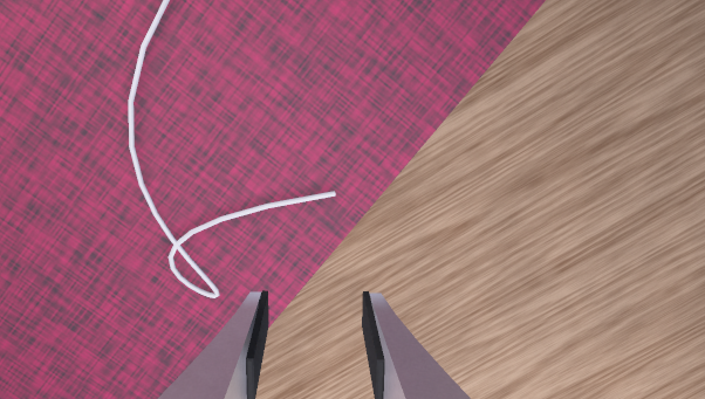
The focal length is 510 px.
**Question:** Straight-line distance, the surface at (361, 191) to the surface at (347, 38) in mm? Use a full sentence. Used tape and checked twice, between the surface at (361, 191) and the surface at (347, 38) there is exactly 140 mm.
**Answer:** Measured point to point, the surface at (361, 191) and the surface at (347, 38) are 140 mm apart.

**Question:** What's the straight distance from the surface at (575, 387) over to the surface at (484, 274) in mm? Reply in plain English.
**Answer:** Straight-line distance, the surface at (575, 387) to the surface at (484, 274): 160 mm.

